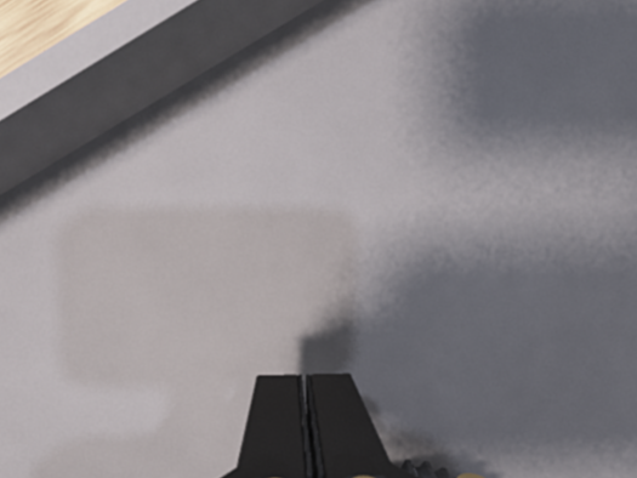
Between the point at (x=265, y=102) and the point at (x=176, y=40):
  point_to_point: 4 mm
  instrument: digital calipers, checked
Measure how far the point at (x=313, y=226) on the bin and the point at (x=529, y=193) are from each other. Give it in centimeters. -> 5.5 centimetres.
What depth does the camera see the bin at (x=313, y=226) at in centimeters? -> 13.7 centimetres.
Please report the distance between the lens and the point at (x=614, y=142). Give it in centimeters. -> 13.9 centimetres.
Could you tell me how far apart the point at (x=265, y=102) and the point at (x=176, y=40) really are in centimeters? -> Roughly 4 centimetres. The 4 mm figure must have the wrong number or unit.
